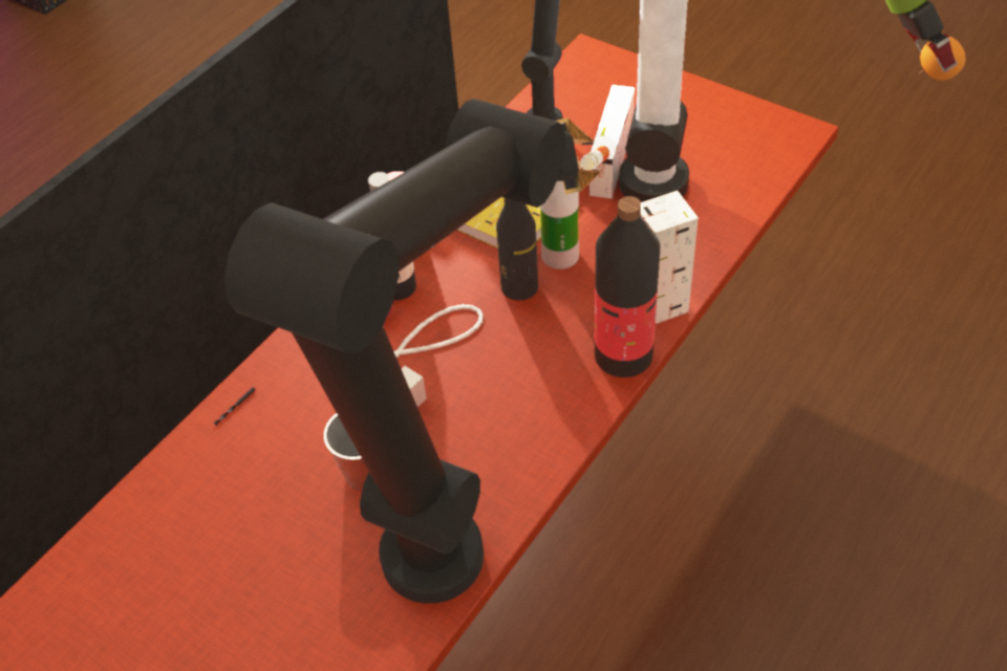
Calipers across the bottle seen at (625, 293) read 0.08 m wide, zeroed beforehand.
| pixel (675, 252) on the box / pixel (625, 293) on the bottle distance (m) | 0.13 |
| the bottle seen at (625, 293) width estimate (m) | 0.08 |
